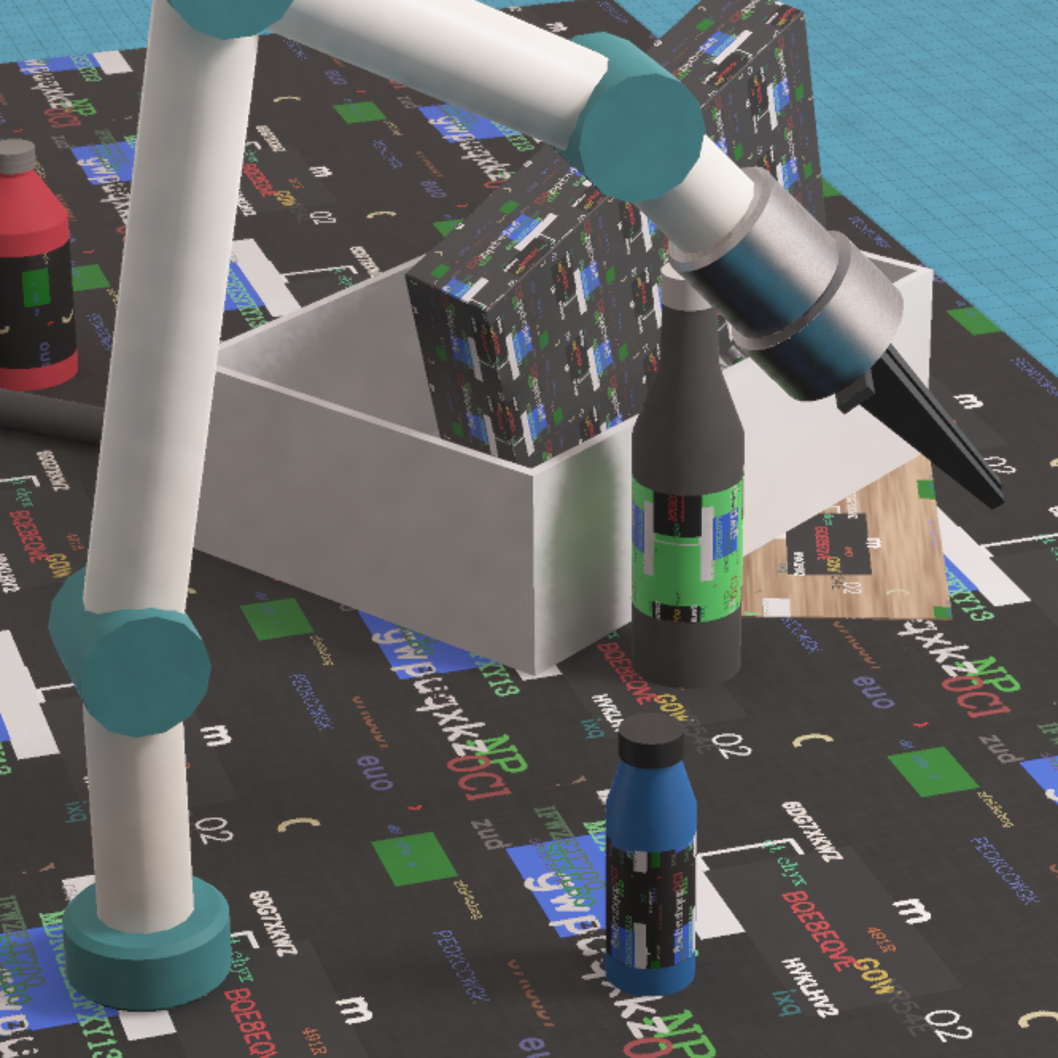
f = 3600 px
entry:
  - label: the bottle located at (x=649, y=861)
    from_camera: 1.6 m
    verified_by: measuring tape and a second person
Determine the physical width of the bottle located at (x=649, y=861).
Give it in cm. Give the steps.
Distance from the camera ≈ 160.0 cm (your figure)
Edge pixels: (605, 854), (696, 854)
Apparent size = 696 − 605 = 91 px
Physical size = distance from the camera × apparent size ÷ focal length = 160.0 × 91 ÷ 3600 = 4.0 cm
